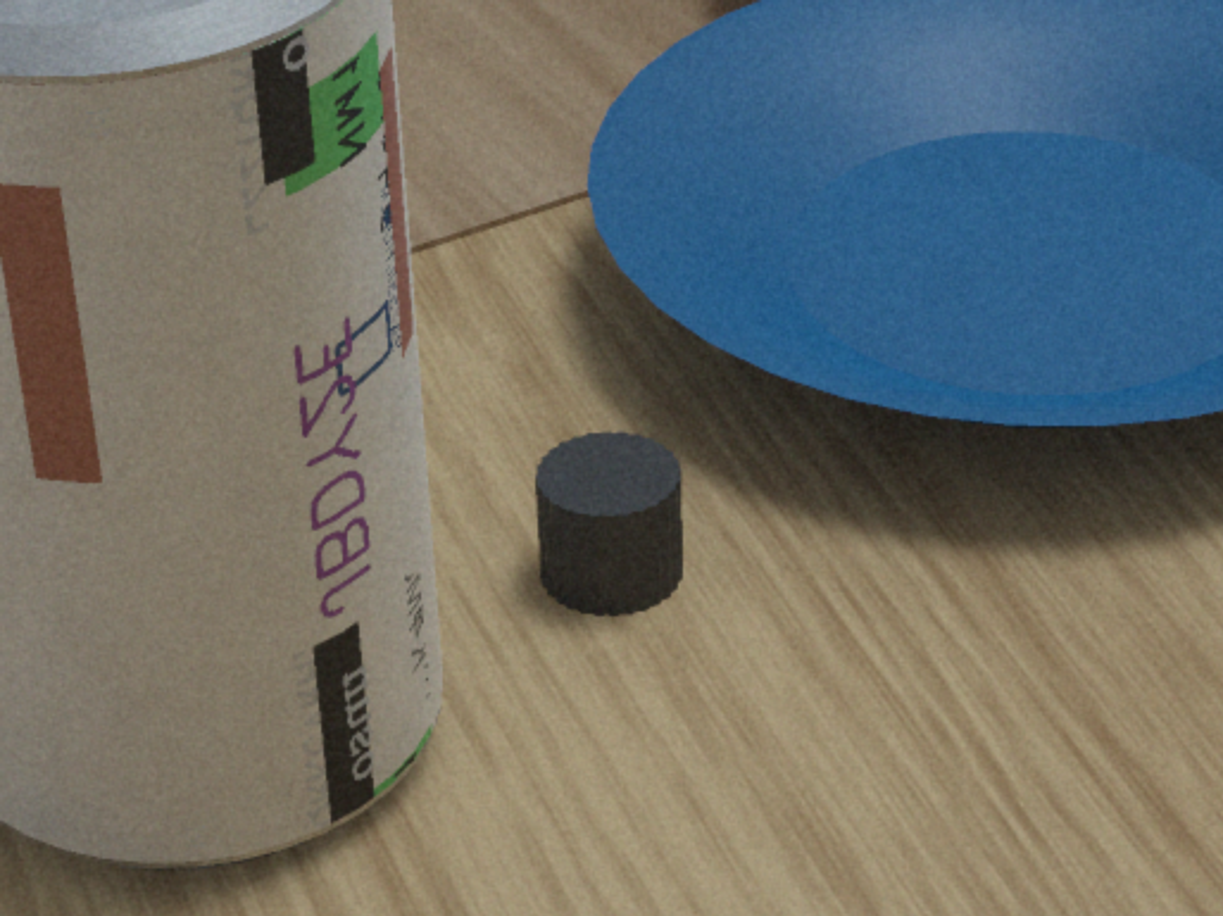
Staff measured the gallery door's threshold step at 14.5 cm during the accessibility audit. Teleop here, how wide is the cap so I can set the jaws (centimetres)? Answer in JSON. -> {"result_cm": 2}
